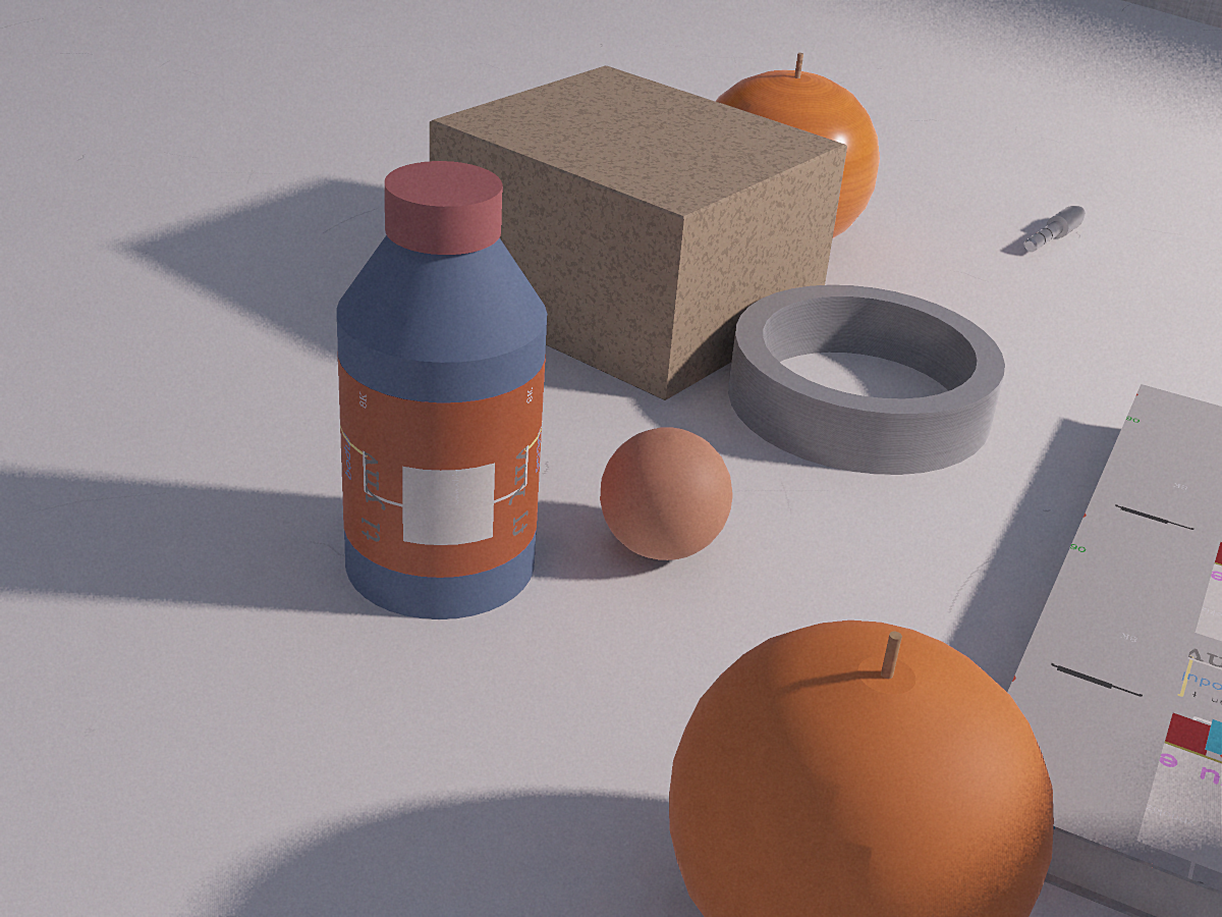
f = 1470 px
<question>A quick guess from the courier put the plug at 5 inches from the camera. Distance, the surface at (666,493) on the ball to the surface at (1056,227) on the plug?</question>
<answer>13 inches.</answer>
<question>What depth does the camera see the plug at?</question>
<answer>26.3 inches.</answer>
